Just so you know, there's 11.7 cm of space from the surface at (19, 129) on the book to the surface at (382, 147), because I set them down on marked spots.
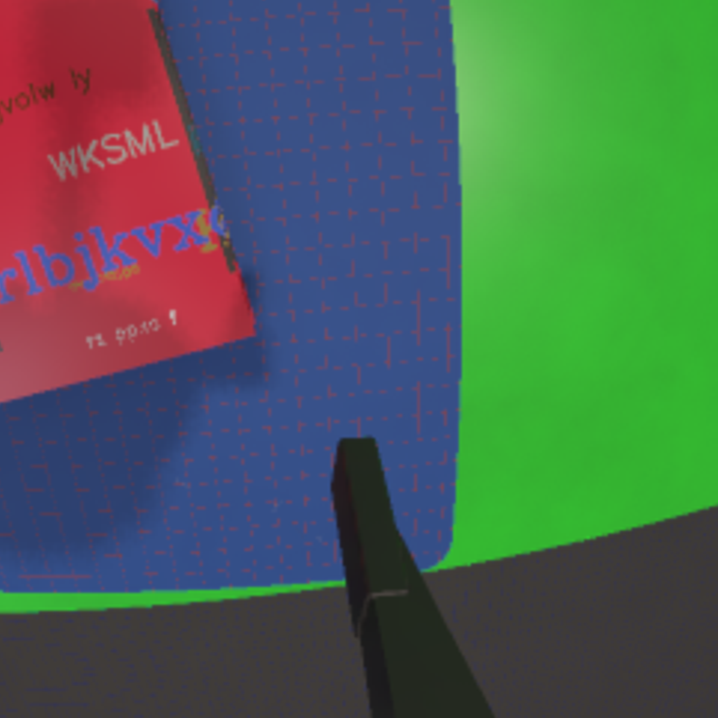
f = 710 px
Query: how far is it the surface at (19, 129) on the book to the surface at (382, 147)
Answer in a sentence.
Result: I get 11.7 cm.
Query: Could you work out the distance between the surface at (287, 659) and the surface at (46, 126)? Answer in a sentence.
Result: It comes to 119.8 cm.
